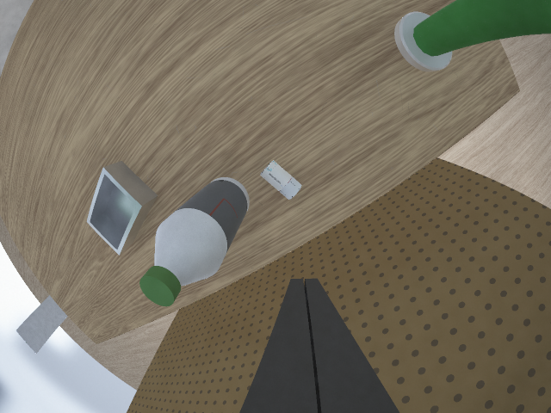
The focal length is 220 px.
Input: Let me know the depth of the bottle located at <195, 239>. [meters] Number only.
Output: 0.173
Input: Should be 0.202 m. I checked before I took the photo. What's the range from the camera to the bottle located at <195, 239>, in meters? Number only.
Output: 0.202
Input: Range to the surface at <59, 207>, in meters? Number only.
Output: 0.425
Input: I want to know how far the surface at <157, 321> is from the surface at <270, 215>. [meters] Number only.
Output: 2.061
